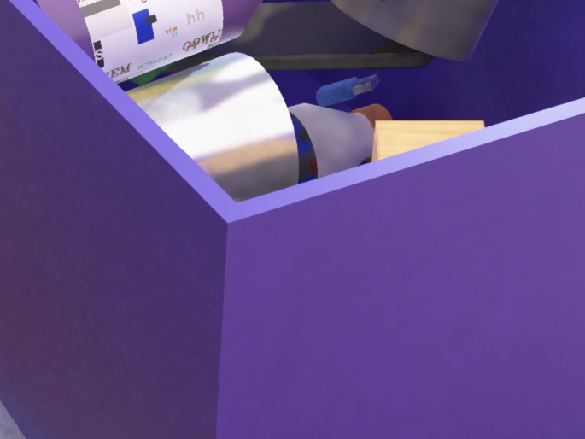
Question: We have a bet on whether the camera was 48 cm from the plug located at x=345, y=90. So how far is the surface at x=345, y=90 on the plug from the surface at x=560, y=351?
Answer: Roughly 27.7 cm.

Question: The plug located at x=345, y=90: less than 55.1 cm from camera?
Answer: Nope

